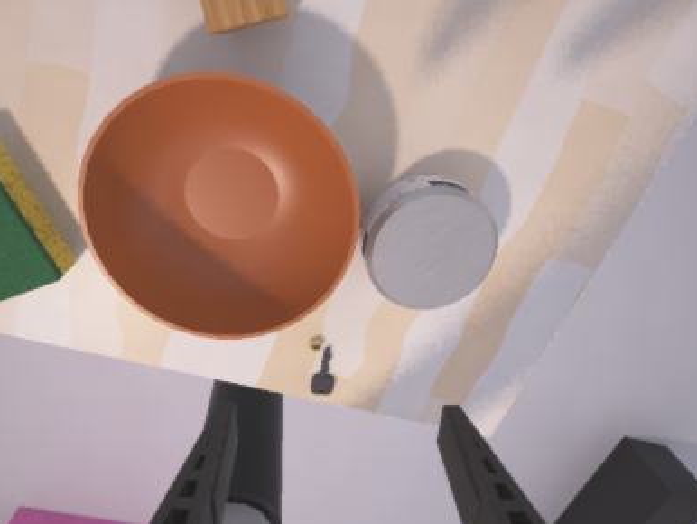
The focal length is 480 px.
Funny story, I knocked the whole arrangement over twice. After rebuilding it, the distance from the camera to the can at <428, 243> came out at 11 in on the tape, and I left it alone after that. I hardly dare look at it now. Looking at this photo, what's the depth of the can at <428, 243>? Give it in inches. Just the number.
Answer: 11
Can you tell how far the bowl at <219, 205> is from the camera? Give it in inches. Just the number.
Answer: 11.2
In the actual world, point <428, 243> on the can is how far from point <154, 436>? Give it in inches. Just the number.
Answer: 44.3
